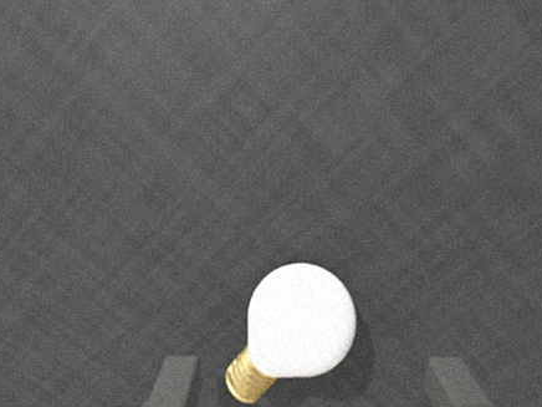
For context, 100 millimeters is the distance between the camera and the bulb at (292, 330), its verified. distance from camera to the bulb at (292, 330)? 100 millimeters
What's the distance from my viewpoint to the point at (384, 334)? about 138 millimeters
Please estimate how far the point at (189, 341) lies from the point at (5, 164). about 93 millimeters
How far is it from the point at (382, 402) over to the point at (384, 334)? about 35 millimeters
